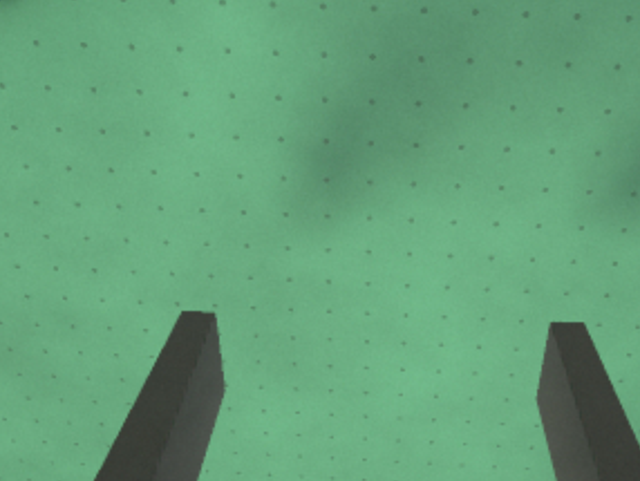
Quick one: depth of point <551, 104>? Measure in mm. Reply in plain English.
Measured from the camera, point <551, 104> is 156mm away.
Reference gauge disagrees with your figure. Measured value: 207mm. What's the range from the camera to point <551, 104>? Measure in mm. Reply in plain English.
The scene depth at point <551, 104> is 207mm.
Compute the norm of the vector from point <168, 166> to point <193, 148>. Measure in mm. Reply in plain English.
As the crow flies, point <168, 166> to point <193, 148> is 13mm.
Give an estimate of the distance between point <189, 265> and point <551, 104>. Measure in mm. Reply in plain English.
A string stretched from point <189, 265> to point <551, 104> would measure 151mm.
